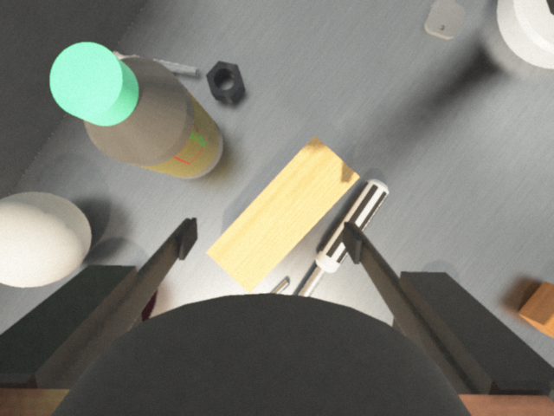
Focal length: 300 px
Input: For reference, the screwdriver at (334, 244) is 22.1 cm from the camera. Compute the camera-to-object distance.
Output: 22.1 cm
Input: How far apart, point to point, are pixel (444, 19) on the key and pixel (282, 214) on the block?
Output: 19.7 cm
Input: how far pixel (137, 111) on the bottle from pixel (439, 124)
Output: 21.5 cm
